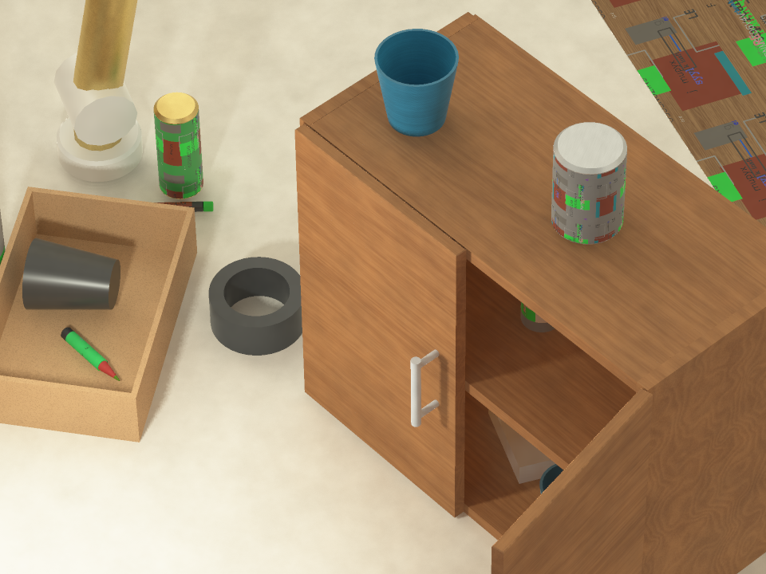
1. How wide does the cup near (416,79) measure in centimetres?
about 8cm
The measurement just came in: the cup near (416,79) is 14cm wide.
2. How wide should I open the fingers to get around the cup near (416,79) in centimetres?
14cm
